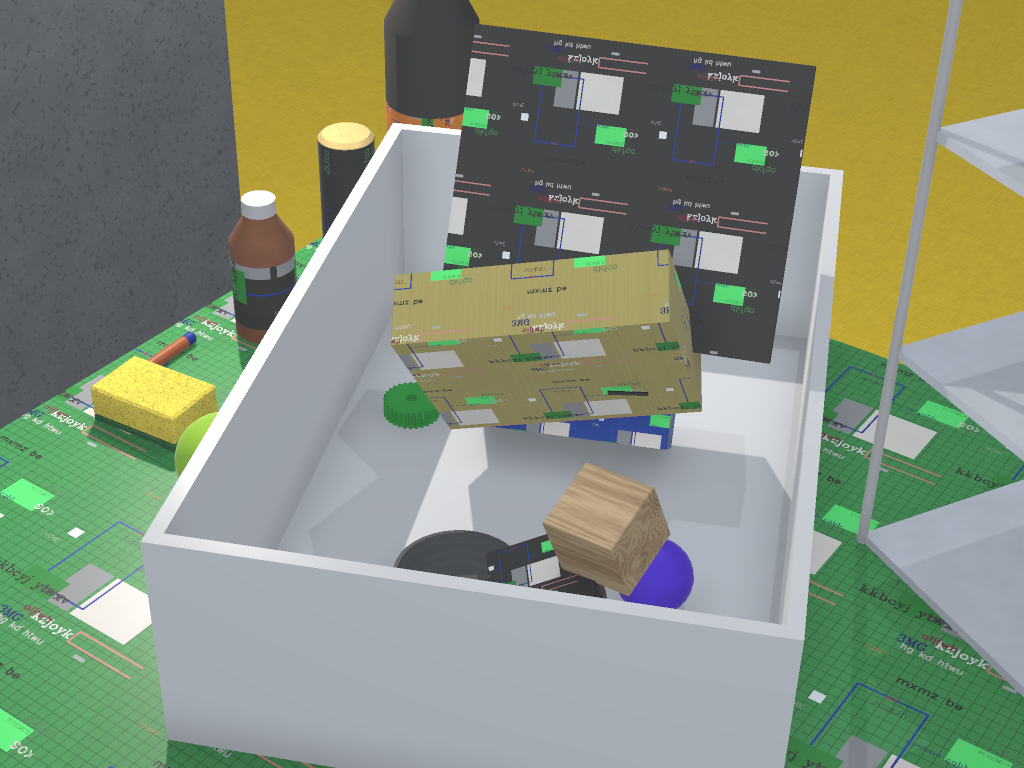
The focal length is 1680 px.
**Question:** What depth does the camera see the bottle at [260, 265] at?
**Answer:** About 146.4 cm

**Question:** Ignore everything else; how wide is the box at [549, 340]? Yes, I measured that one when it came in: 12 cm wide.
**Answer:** 12 cm

